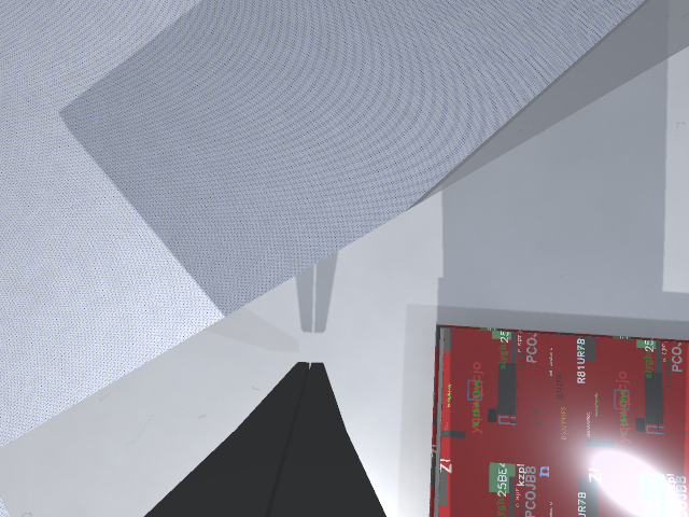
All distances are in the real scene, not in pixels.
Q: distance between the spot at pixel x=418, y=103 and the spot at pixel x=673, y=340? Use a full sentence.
As the crow flies, the spot at pixel x=418, y=103 to the spot at pixel x=673, y=340 is 115.2 cm.
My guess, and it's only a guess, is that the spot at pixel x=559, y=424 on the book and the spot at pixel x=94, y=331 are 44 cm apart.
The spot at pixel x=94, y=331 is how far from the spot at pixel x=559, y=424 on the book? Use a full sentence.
Between the spot at pixel x=559, y=424 on the book and the spot at pixel x=94, y=331, the distance is 132.1 cm.
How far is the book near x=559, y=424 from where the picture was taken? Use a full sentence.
The camera is separated from the book near x=559, y=424 by 14.3 cm.
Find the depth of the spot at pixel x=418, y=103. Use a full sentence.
The spot at pixel x=418, y=103 is at a depth of 114.2 cm.
